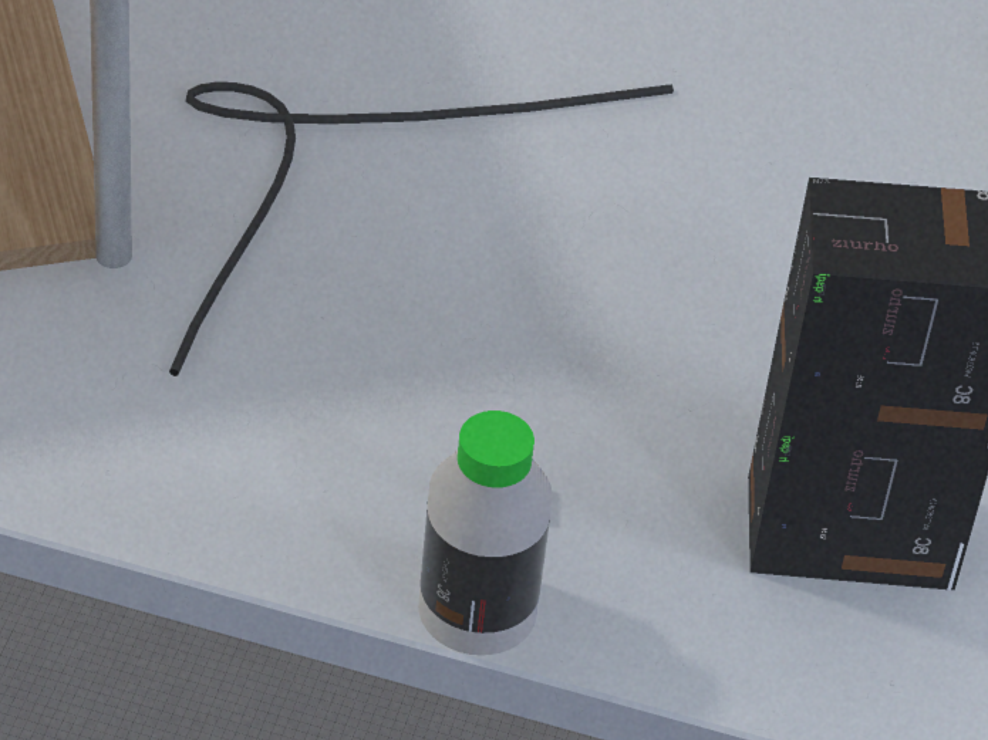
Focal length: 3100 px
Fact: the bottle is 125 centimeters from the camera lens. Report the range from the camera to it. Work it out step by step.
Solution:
Distance ≈ 125.0 cm (given)
No estimate is needed, so the answer is 125.0 cm.
